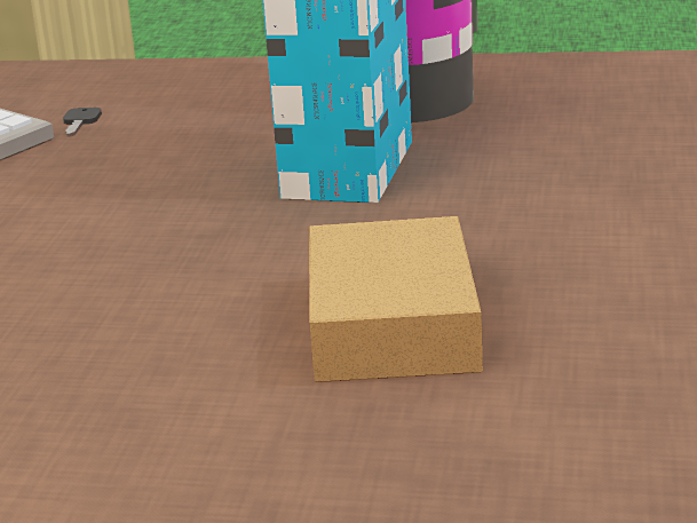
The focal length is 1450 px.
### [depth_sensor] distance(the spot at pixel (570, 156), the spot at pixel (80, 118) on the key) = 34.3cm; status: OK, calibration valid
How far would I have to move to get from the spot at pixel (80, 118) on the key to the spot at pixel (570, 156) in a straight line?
34.3cm.

